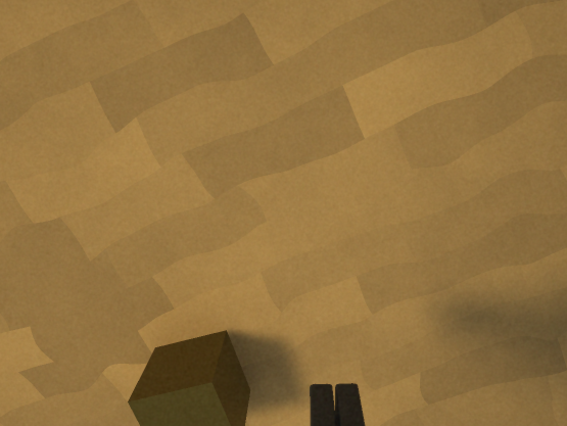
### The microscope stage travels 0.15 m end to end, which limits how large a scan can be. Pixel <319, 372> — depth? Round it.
Around 0.24 m

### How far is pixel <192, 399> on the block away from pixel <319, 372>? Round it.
Around 0.07 m

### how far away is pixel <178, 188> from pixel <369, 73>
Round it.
Around 0.1 m

